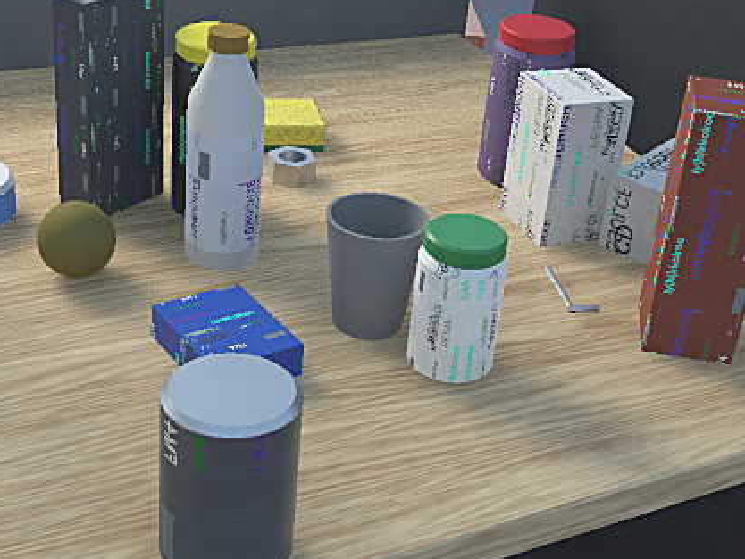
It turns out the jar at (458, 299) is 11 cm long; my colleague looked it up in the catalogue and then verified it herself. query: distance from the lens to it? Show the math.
True size ≈ 11.0 cm, as given
Endpoints: (447, 382), (468, 215)
Apparent size = sqrt((468 - 447)^2 + (382 - 215)^2) = 168 px
Focal length ≈ 1280 px
Distance from the camera = focal length * true size / apparent size = 1280 * 11.0 / 168 = 83.8 cm
